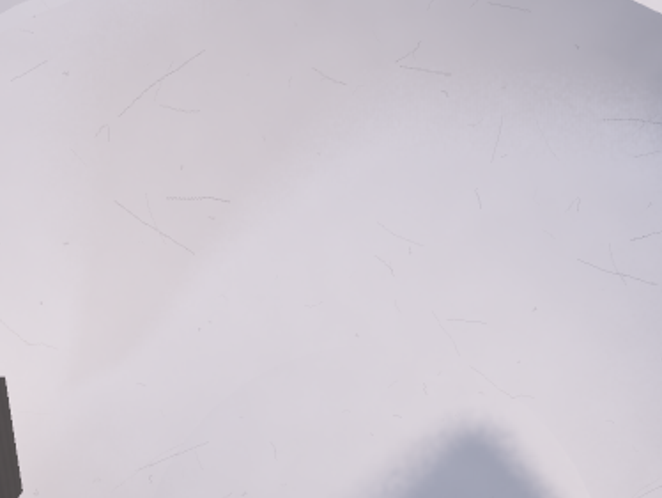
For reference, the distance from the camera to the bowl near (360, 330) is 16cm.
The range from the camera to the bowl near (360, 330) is 16cm.
